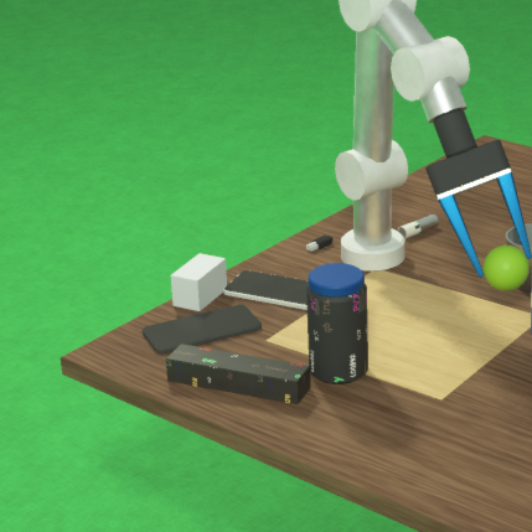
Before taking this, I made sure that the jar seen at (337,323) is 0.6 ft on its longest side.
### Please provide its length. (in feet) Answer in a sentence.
The true length of the jar seen at (337,323), not its pixel size, is 0.6 ft.

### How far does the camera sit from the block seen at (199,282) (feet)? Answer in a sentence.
The block seen at (199,282) has a depth from the camera of 8.2 ft.

